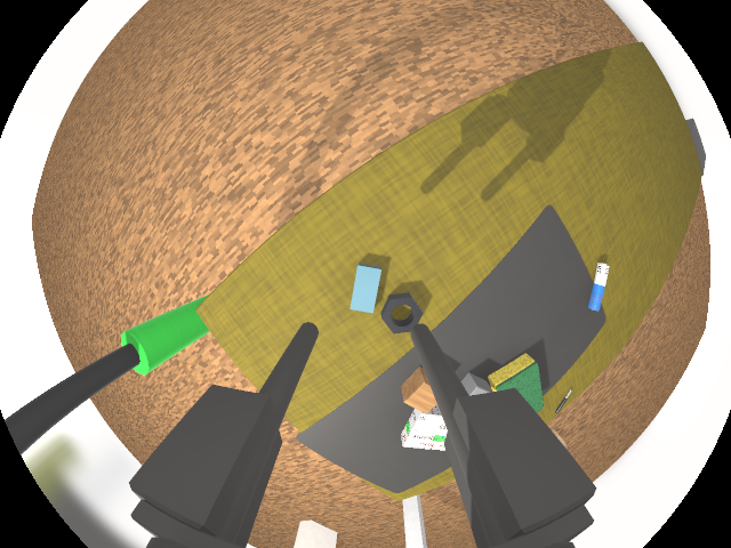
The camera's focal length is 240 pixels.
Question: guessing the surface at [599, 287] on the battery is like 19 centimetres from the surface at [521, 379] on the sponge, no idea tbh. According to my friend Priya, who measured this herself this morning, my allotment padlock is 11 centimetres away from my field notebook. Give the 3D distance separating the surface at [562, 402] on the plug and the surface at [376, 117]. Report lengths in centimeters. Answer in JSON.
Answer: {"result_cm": 117}

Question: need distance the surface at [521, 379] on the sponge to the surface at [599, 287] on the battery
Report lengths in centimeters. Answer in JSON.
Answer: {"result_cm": 18.3}

